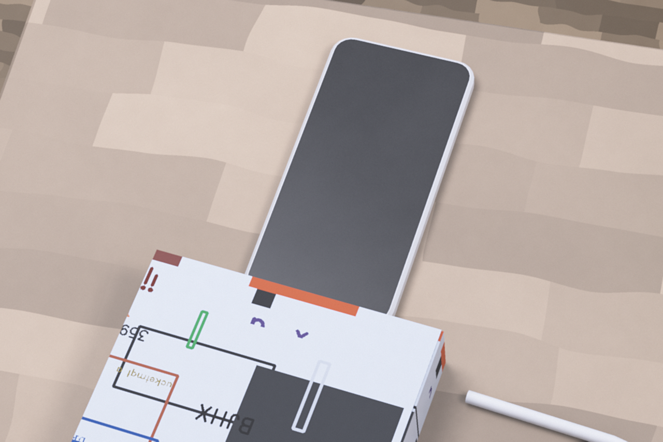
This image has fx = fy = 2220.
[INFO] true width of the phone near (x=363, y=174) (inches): 2.8
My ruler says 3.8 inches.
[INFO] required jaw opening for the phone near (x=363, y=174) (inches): 3.8
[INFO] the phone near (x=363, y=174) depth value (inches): 54.5
